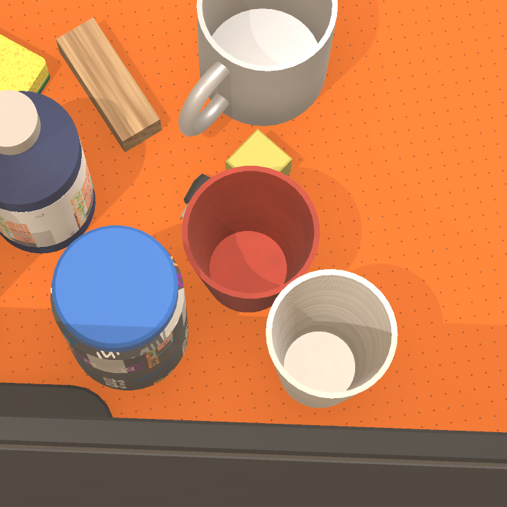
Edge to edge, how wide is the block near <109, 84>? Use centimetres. 2.8
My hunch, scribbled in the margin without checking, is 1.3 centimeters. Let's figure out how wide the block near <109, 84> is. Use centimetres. 2.8
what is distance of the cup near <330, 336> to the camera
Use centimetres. 85.4
